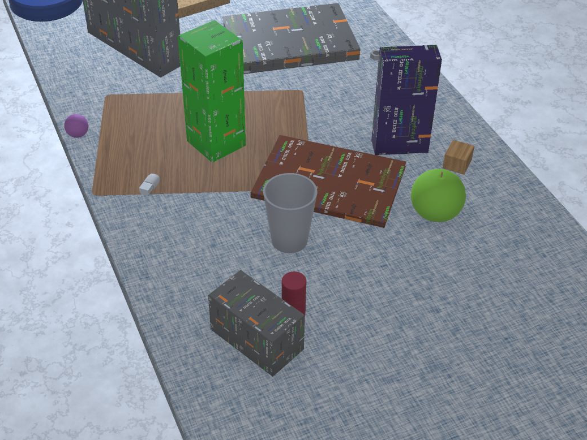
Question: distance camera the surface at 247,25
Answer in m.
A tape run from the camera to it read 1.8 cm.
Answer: Roughly 1.81 m. The 1.8 cm figure must have the wrong number or unit.

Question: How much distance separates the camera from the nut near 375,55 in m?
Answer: 1.77 m

